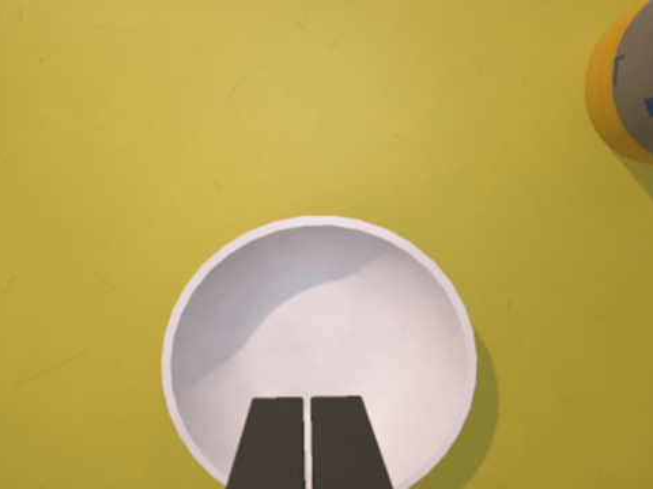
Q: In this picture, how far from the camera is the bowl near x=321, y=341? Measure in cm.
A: 17.9
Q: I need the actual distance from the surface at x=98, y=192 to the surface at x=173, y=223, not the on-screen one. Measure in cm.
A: 3.1
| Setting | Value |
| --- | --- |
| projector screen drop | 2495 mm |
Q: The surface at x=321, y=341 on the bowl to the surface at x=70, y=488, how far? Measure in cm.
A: 12.6
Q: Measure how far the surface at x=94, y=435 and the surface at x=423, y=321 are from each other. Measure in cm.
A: 14.3
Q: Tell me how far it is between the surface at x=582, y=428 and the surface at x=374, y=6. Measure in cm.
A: 18.9
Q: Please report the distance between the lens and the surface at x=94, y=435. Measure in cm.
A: 18.3
